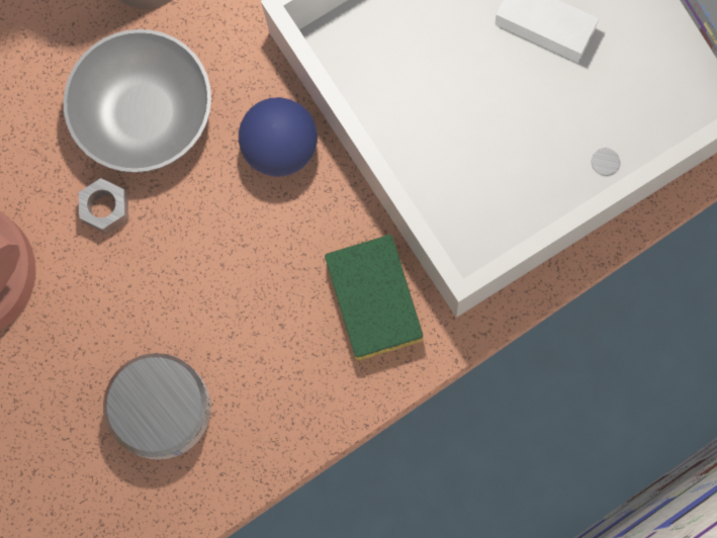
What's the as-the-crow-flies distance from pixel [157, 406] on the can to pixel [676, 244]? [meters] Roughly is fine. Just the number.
1.1
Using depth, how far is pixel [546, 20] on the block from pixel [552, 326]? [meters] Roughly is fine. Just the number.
0.8
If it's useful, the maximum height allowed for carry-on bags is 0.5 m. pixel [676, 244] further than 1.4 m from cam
yes
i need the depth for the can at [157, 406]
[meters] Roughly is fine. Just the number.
1.3
